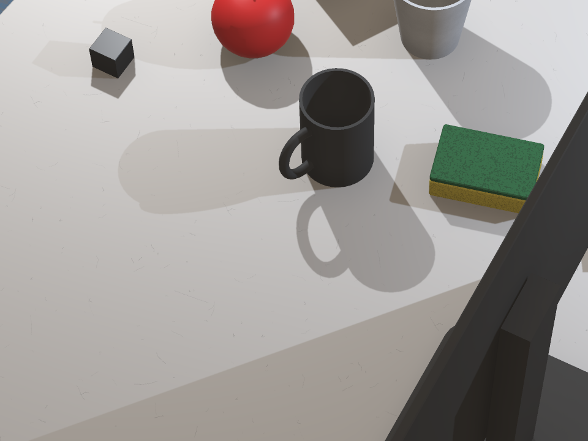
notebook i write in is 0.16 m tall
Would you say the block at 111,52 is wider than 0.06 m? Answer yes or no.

no

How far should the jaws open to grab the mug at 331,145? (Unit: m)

approximately 0.07 m

